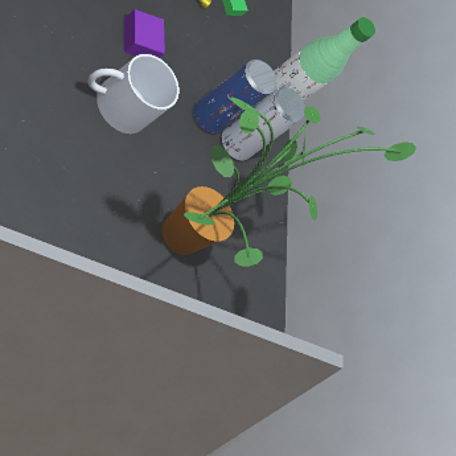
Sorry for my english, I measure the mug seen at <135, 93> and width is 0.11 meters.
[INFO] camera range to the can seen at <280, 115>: 4.52 meters
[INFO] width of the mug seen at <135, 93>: 0.11 meters
